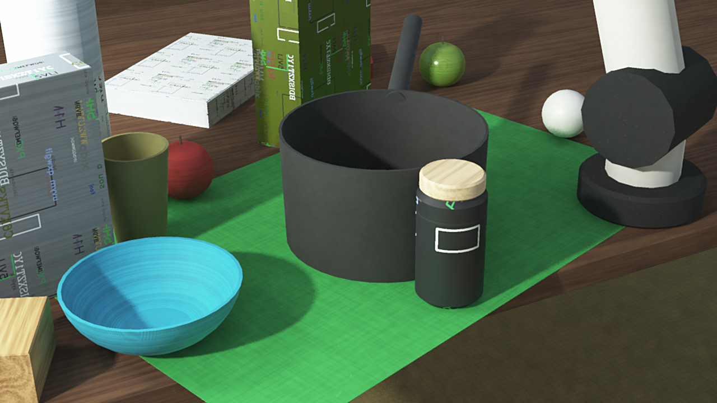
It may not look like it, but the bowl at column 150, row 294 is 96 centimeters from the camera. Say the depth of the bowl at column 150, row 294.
96 centimeters

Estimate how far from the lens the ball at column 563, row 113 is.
125.1 centimeters

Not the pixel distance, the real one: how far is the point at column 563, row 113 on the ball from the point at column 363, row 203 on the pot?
39.3 centimeters

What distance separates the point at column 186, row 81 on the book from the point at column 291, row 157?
43.4 centimeters

